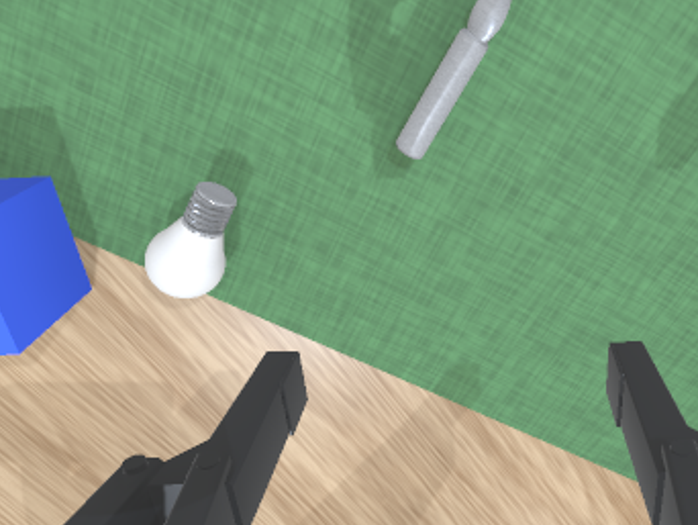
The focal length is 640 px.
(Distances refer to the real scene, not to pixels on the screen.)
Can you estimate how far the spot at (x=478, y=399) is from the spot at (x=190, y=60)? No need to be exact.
About 7 inches, straight-line.

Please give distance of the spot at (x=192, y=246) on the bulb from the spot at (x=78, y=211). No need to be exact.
About 2 inches.

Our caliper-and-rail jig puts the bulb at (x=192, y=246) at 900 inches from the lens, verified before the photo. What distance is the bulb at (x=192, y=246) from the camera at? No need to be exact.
It looks closer to 9 inches, so I'd double-check that 900 inches.

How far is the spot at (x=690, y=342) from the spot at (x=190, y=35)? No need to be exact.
I'd say 8 inches.

